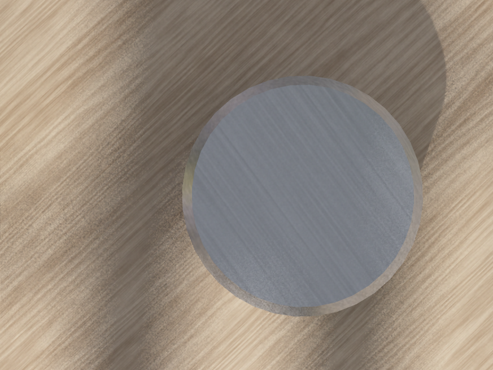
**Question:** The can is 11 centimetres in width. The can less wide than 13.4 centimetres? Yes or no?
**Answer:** yes

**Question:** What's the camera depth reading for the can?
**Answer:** 28 centimetres

